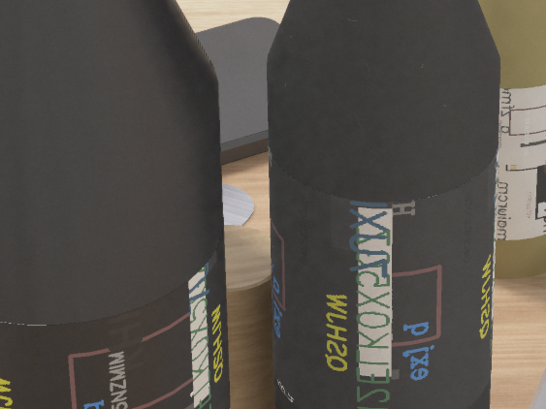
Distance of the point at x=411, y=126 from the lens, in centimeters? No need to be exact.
~70 centimeters
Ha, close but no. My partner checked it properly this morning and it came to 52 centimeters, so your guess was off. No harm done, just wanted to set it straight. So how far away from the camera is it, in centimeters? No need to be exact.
52 centimeters
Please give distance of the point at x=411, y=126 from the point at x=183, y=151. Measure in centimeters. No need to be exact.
~8 centimeters
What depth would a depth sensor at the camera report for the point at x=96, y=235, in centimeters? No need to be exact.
~45 centimeters
